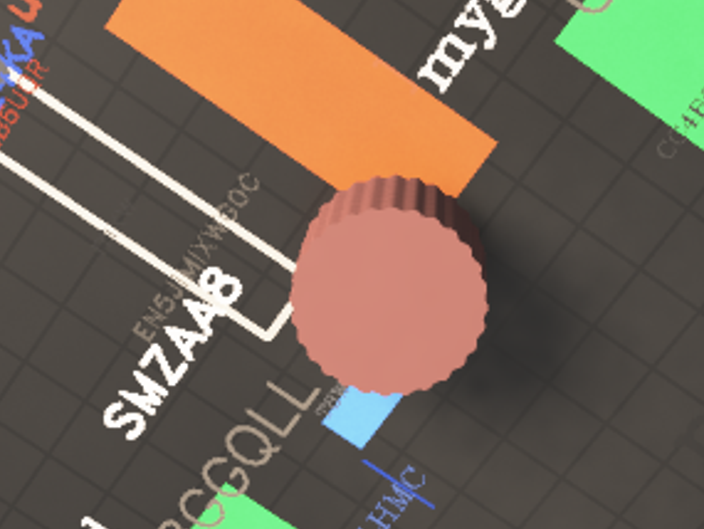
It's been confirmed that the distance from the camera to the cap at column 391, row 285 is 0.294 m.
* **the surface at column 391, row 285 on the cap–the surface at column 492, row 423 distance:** 0.046 m
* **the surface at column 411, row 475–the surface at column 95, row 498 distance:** 0.063 m
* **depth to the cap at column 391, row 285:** 0.294 m
